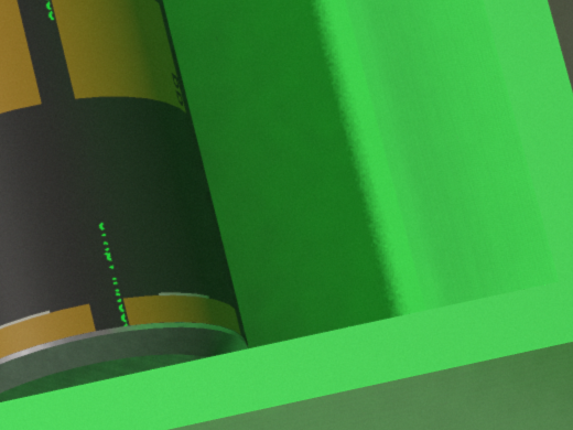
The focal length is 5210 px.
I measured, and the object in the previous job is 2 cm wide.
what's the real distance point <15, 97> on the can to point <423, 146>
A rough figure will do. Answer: Around 8 cm.
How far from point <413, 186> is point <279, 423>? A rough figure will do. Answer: Around 16 cm.
